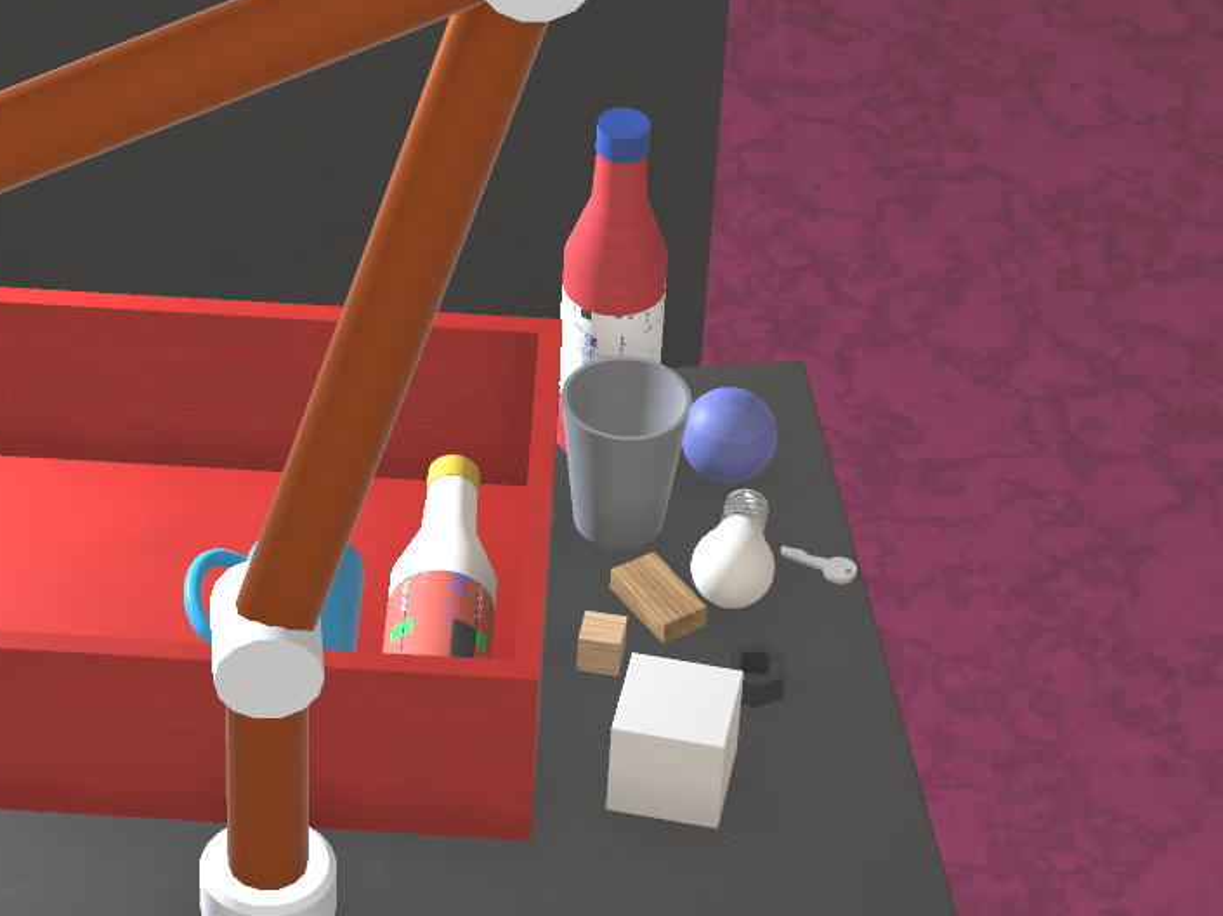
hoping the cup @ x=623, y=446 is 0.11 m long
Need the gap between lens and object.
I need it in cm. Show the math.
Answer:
Actual size: about 11.0 cm
Edge pixels: (592, 541), (636, 357)
Size in pixels = sqrt((636 - 592)^2 + (541 - 357)^2) = 189 px
Focal length: about 4280 px
Depth = focal length * actual size / size in pixels = 4280 * 11.0 / 189 = 249.1 cm
